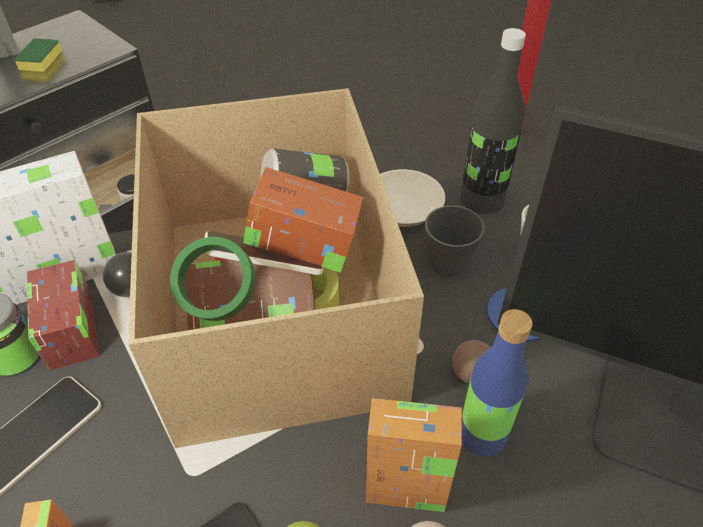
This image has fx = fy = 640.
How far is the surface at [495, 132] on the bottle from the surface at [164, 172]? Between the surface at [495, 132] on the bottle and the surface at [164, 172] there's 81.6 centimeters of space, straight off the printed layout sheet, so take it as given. From what you told me, 81.6 centimeters.
